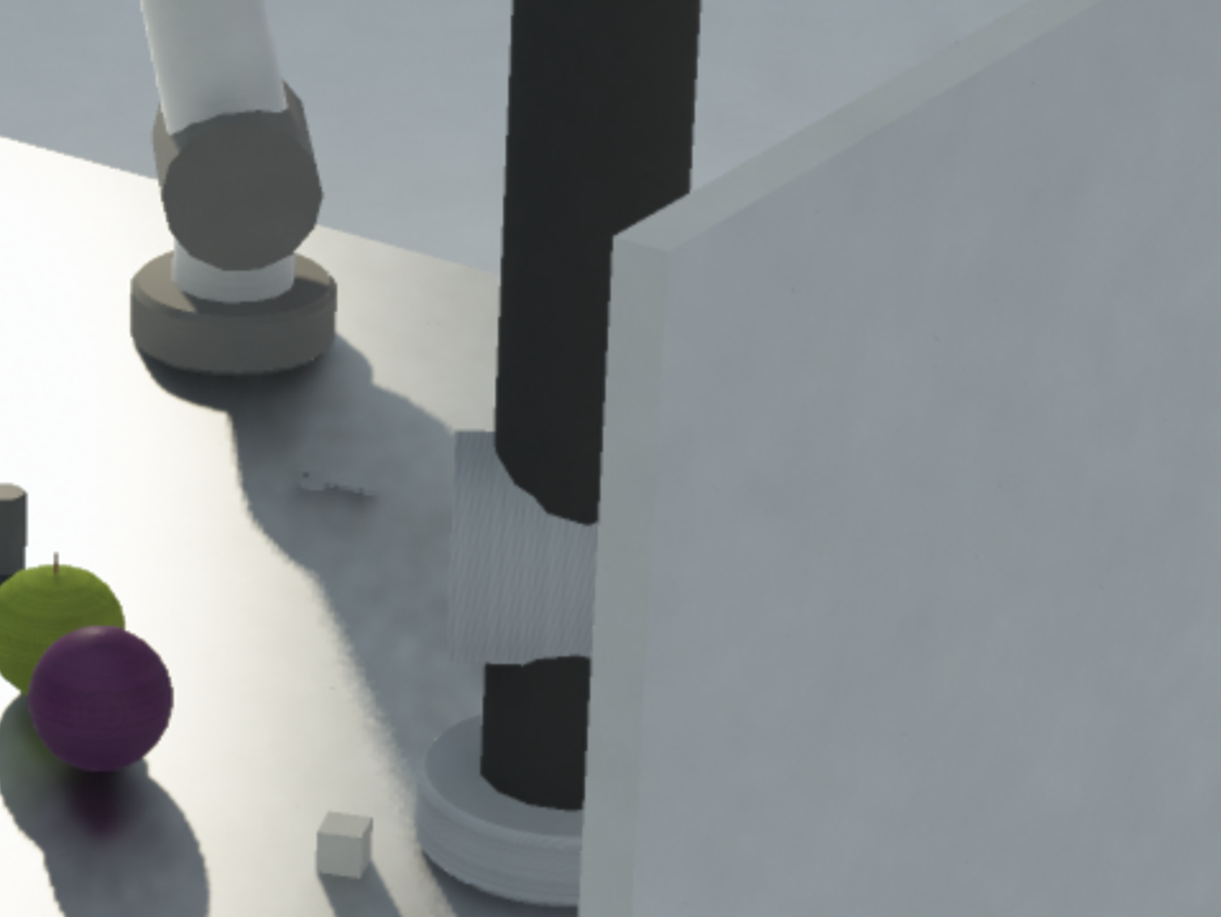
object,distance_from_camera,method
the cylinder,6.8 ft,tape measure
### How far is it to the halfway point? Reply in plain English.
That would be 3.4 ft.

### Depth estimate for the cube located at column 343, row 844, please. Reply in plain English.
The depth is 6.1 ft.

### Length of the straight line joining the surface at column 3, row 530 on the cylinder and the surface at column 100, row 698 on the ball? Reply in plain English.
I get 0.6 ft.

